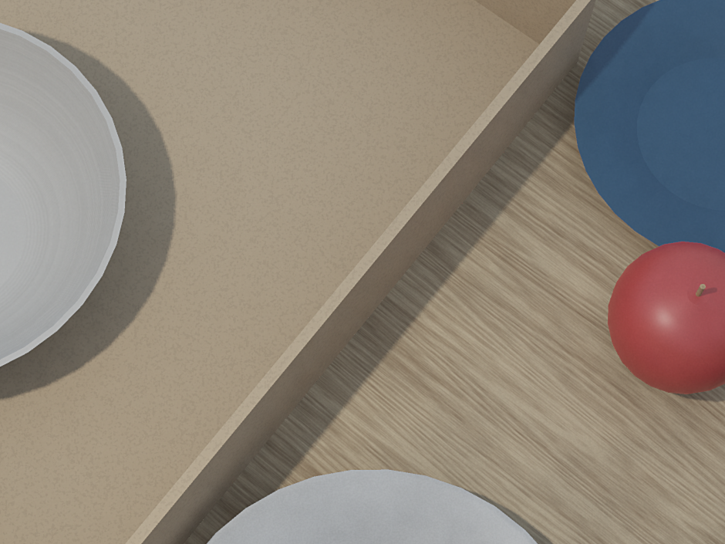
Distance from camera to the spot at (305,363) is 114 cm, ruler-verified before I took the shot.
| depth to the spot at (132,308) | 121 cm. |
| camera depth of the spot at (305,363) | 114 cm. |
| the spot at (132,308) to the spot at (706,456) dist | 39 cm. |
